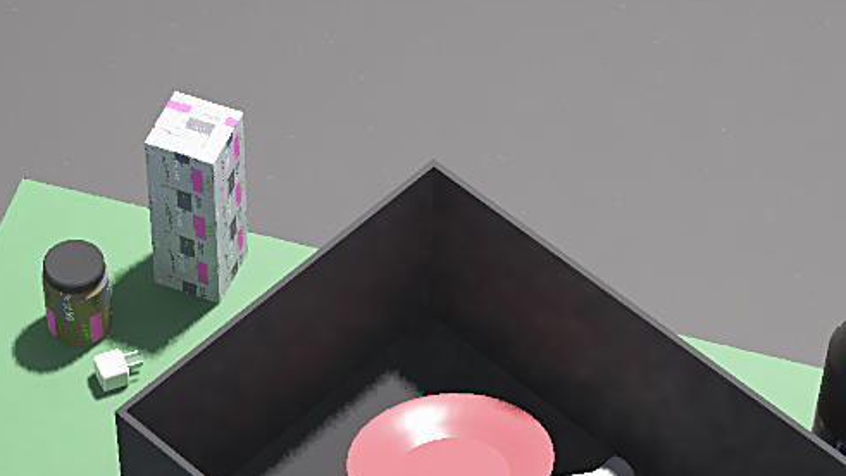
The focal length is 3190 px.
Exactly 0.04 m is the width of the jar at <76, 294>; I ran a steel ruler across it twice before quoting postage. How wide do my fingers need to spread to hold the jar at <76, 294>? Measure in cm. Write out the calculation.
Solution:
Real span: about 4.0 cm (your figure)
No estimate is needed, so the answer is 4.0 cm.
